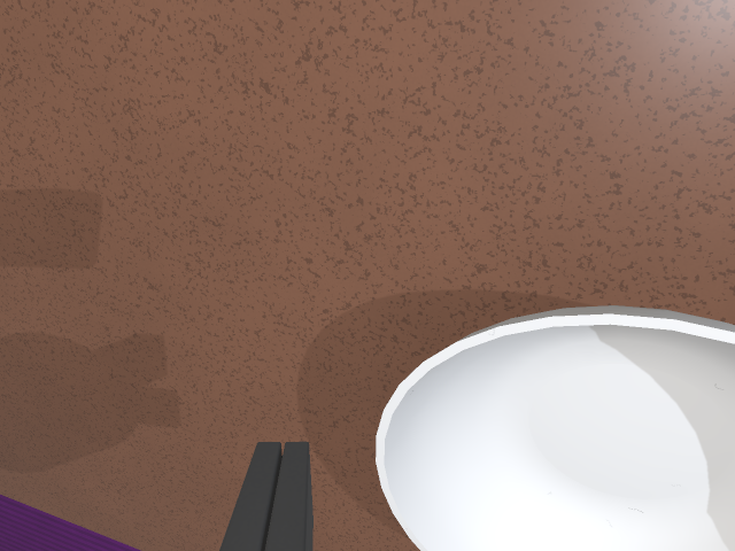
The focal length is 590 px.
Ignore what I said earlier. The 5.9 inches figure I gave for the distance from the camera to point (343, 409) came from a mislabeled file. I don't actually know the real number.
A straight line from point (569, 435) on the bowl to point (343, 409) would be 3.6 inches long.
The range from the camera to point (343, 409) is 9.9 inches.
